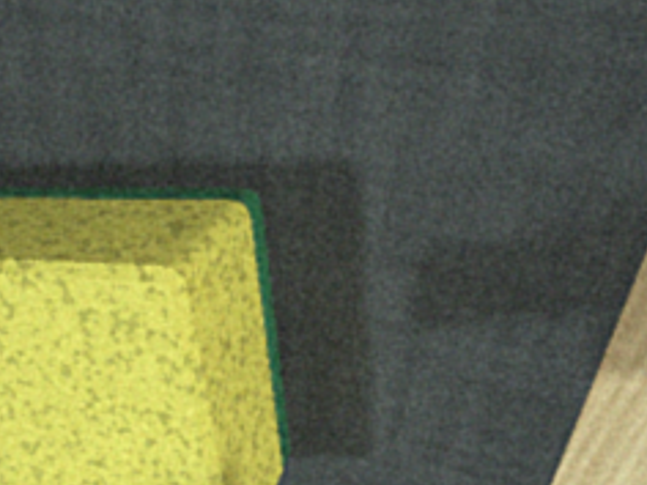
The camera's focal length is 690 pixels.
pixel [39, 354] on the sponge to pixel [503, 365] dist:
9.3 centimeters
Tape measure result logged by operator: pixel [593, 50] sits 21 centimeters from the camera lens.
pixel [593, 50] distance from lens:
21 centimeters
